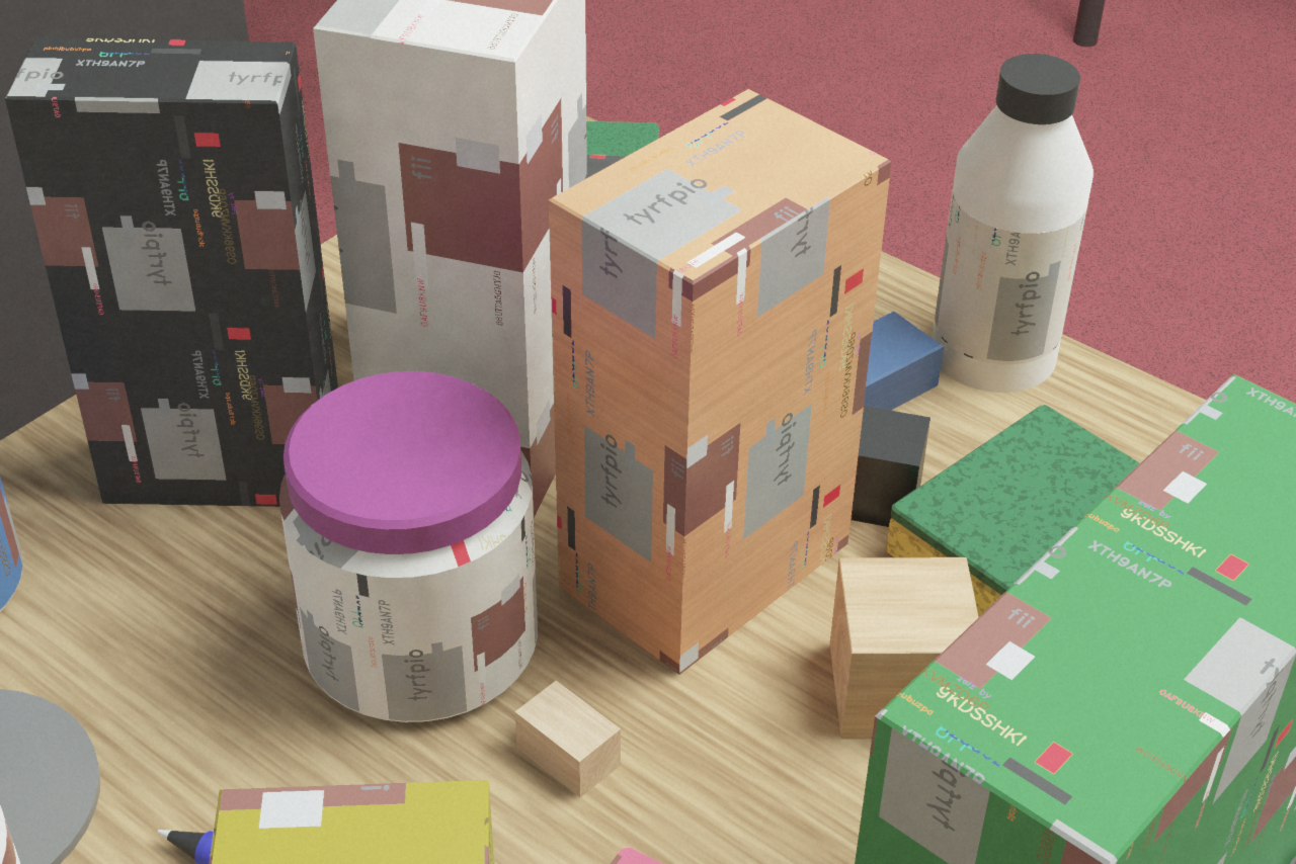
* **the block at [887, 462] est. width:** 24mm
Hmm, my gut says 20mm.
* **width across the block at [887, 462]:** 24mm
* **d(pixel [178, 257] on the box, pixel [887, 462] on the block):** 265mm
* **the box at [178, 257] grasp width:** 94mm
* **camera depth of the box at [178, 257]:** 660mm
